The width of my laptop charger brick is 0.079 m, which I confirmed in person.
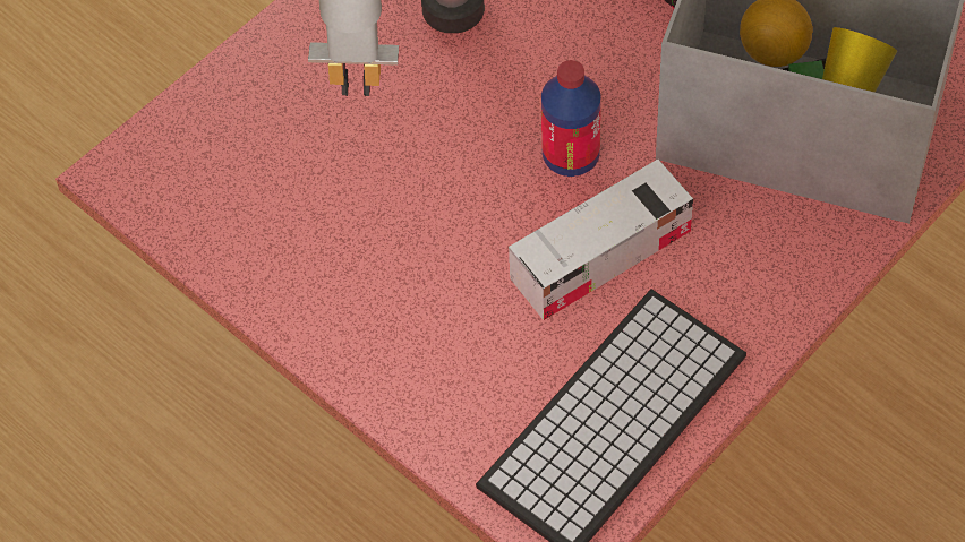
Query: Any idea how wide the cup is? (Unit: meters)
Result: About 0.07 m
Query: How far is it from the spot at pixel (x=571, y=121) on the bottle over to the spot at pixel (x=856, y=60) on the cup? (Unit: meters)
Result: About 0.32 m
